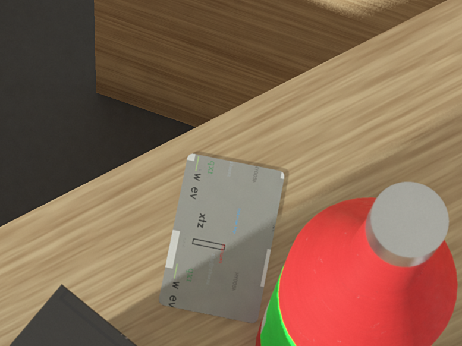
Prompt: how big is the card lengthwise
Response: close to 86 millimetres

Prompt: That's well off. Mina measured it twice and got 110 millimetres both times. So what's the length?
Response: The stated value is 110 millimetres.

